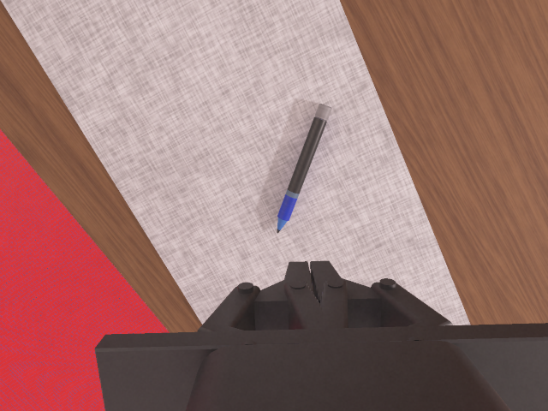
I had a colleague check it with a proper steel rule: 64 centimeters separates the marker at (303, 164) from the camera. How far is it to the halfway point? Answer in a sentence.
That comes to 32 centimeters.
